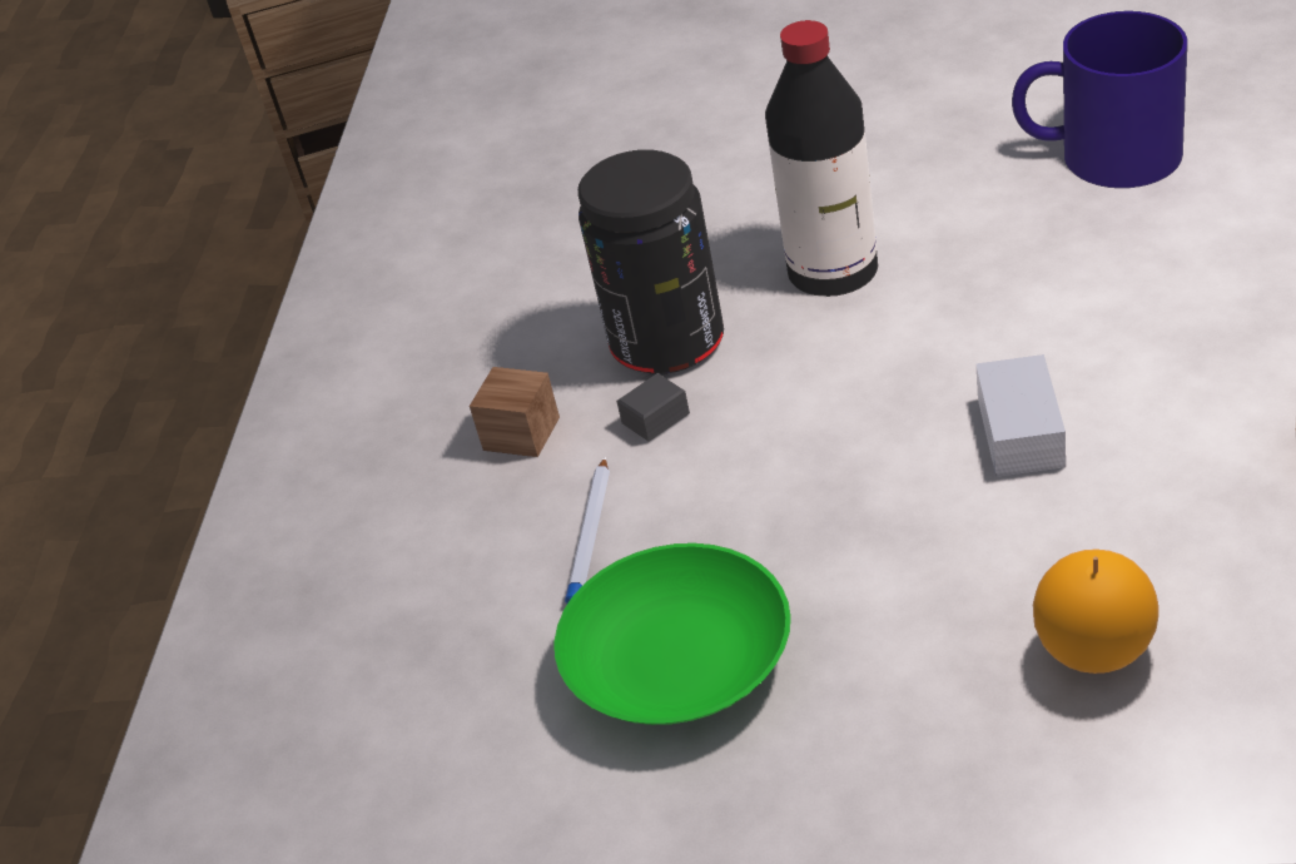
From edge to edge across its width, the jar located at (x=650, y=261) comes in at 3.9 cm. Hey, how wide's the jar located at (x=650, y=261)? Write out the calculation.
Actual size = 3.9 cm (your figure)
There's nothing to calculate: the width is 3.9 cm.
